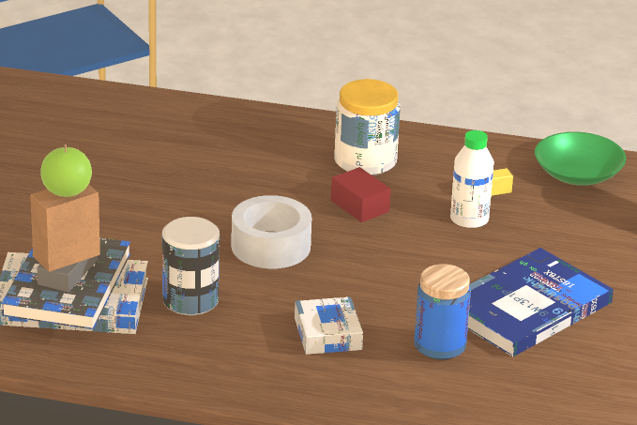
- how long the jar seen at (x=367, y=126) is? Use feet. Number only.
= 0.4
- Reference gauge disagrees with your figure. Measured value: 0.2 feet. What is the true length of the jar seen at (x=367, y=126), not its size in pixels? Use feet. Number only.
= 0.2
